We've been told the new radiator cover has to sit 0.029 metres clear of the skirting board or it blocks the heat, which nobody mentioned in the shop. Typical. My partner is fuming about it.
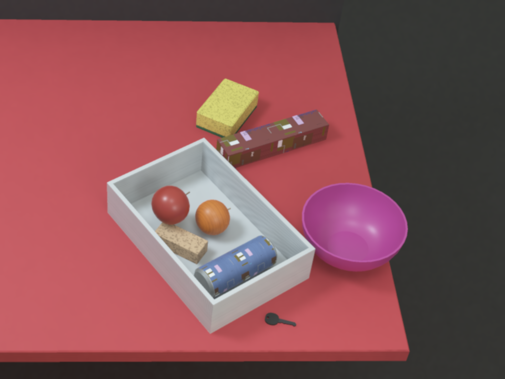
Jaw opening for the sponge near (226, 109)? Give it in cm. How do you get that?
Distance from the camera ≈ 182.1 cm
Endpoints: (209, 96), (244, 122)
Apparent size = √((244 - 209)² + (122 - 96)²) = 44 px
Focal length ≈ 970 px
Physical size = distance from the camera · apparent size / focal length = 182.1 · 44 / 970 = 8.3 cm
